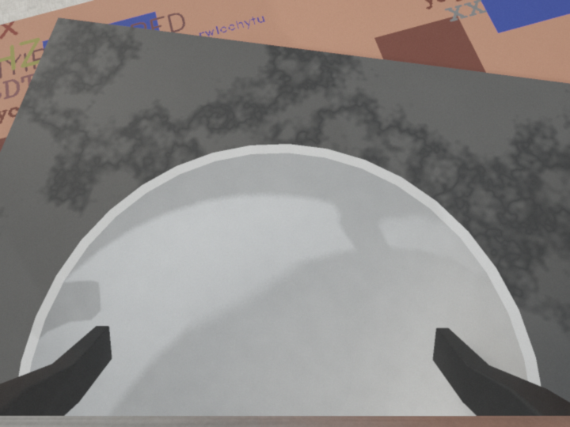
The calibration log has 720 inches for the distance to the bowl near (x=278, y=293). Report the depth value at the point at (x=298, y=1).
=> Approx. 7.5 inches
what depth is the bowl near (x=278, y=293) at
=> It looks closer to 5.7 inches, so I'd double-check that 720 inches.
